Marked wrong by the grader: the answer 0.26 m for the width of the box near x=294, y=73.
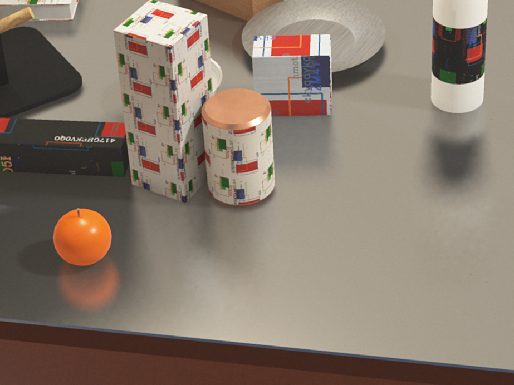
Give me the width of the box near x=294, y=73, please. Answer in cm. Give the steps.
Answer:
Distance from the camera ≈ 184.4 cm
Opposite edges: (253, 76), (331, 74)
Span in pixels = √((331 − 253)² + (76 − 74)²) = 78 px
Focal length ≈ 1610 px
Physical span = distance from the camera × span in pixels / focal length = 184.4 × 78 / 1610 = 8.9 cm
